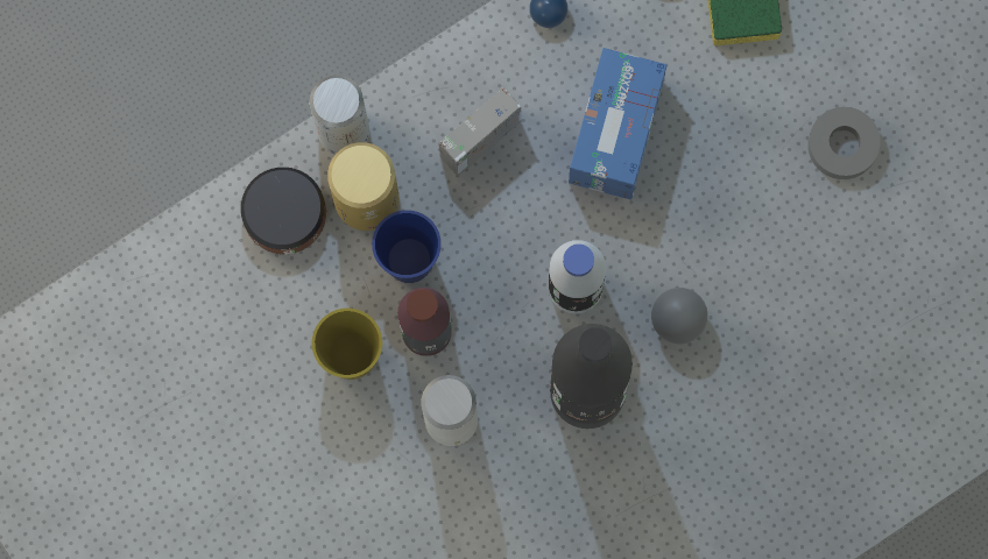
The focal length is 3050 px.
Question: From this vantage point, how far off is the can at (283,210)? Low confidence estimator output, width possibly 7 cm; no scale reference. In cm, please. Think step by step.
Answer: Physical span ≈ 8.4 cm
Opposite edges: (241, 210), (325, 210)
Span in pixels = 325 − 241 = 84 px
Depth = focal length × physical span / span in pixels = 3050 × 8.4 / 84 = 305.0 cm
